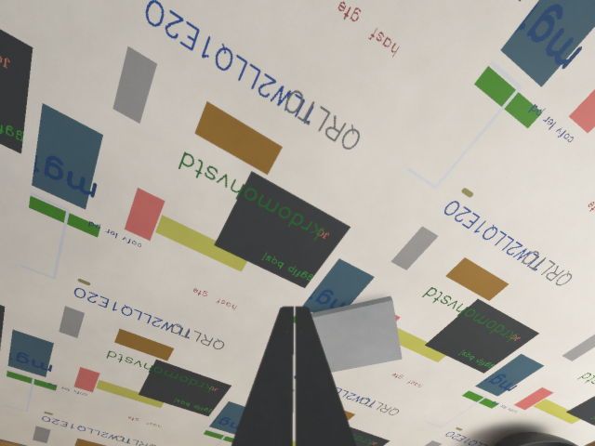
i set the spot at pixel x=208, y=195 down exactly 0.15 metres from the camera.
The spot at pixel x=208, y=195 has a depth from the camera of 0.15 metres.
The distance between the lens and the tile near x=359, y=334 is 0.193 metres.
